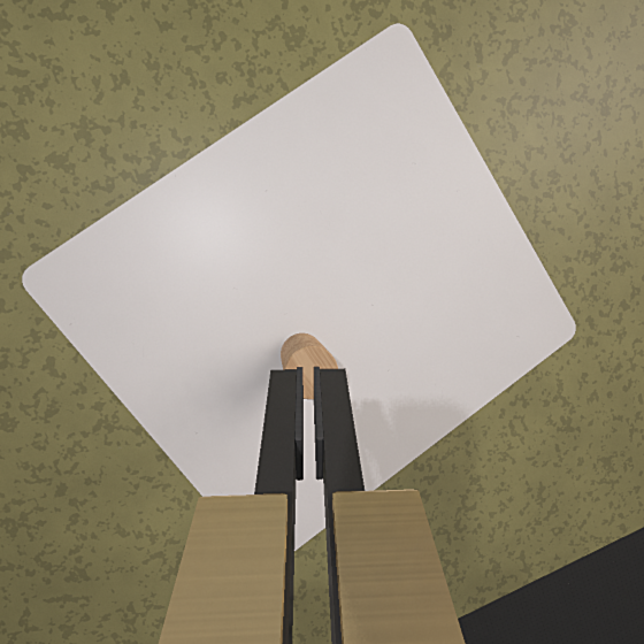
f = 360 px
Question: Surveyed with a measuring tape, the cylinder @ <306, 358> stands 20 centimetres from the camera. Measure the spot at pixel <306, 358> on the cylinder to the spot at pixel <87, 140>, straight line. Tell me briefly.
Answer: I get 19.2 centimetres.

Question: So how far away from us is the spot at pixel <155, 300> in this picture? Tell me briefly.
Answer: It's 24.1 centimetres away.

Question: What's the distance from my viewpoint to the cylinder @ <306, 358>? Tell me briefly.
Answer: Depth: 20 centimetres.

